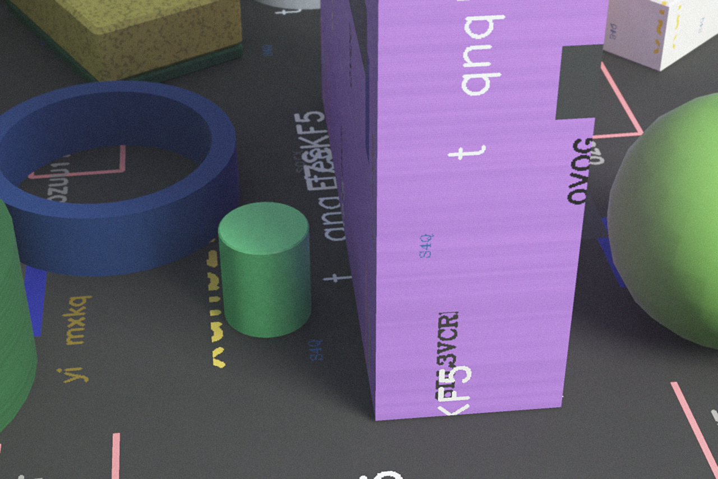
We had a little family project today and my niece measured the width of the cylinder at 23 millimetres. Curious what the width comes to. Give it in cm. 2.3 centimetres
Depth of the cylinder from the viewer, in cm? 34.3 centimetres
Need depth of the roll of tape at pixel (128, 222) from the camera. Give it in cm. 37 centimetres
